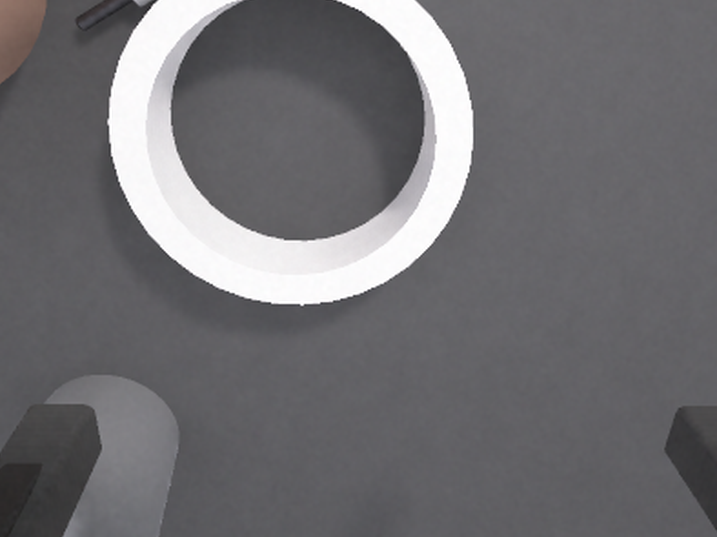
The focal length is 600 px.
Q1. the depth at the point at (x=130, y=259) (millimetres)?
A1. 194

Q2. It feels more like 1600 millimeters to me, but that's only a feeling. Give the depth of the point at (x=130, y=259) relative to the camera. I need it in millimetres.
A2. 194

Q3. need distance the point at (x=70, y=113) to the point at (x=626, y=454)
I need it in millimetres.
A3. 227

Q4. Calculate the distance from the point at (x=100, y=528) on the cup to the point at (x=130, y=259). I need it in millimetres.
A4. 78

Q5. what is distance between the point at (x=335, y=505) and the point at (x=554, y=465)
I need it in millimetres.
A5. 85

